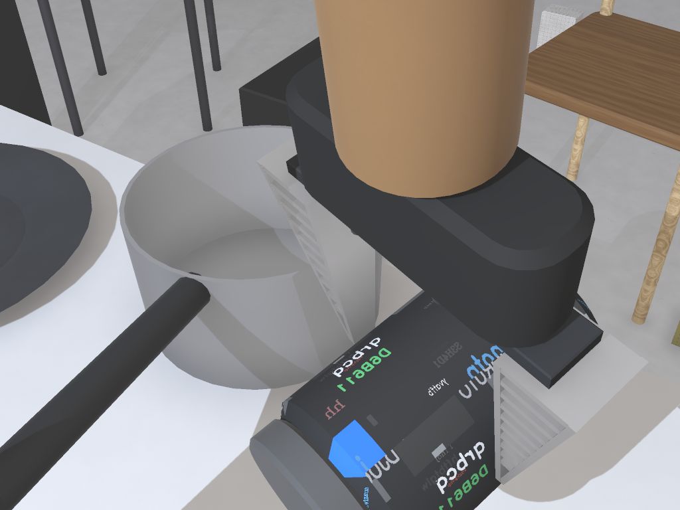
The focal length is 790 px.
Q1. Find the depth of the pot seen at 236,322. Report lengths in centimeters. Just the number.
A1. 46.4

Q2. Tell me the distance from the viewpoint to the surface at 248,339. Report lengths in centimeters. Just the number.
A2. 47.3

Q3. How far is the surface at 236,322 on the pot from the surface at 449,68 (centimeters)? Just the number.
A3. 33.4

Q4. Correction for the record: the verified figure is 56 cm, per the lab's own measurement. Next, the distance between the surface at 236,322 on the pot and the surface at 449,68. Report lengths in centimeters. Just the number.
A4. 56

